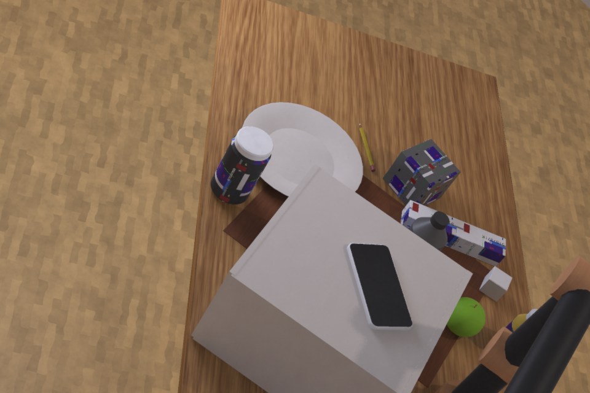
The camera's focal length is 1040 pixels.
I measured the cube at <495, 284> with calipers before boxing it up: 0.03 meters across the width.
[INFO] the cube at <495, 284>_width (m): 0.03
